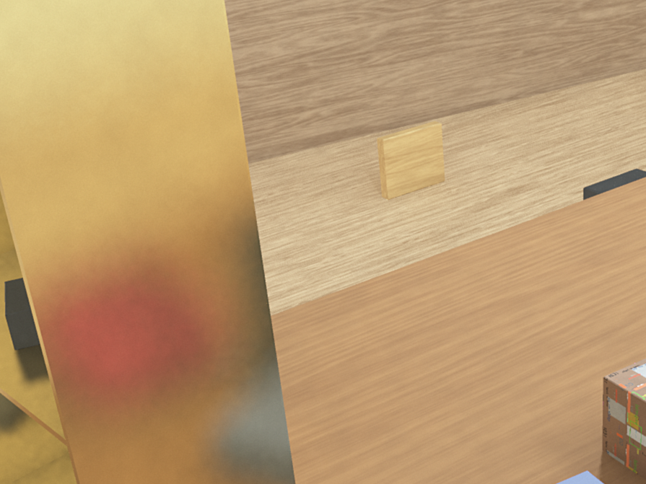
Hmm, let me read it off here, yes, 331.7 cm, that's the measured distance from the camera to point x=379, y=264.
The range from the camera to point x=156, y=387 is 66.9 cm.
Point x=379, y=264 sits 331.7 cm from the camera.
